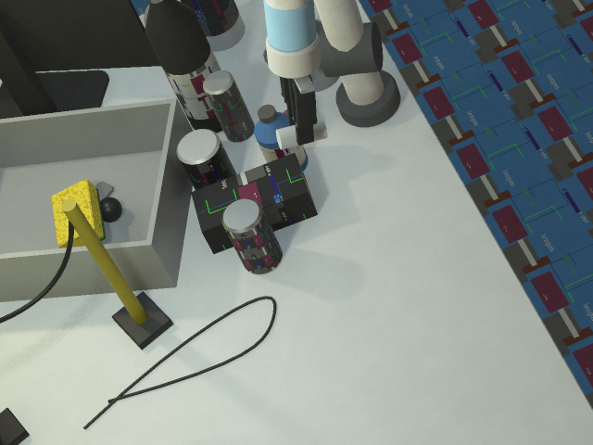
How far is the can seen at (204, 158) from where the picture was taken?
2.46 meters

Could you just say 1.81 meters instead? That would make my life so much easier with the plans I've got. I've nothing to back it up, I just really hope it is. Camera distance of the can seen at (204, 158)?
2.46 meters

